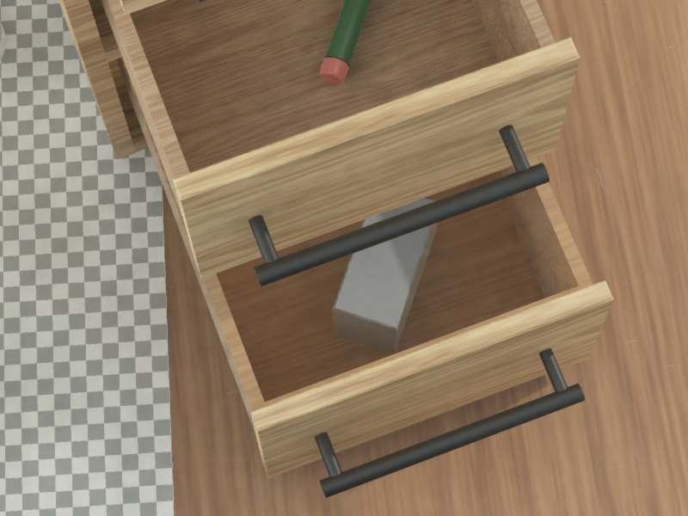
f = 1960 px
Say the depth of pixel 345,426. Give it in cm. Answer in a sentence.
I'd say 113.4 centimetres.

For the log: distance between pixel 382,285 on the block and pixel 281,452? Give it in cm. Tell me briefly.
11.6 centimetres or so.

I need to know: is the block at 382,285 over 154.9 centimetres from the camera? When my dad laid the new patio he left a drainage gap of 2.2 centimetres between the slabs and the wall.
no

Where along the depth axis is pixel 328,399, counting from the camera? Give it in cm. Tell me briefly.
About 106.9 centimetres.

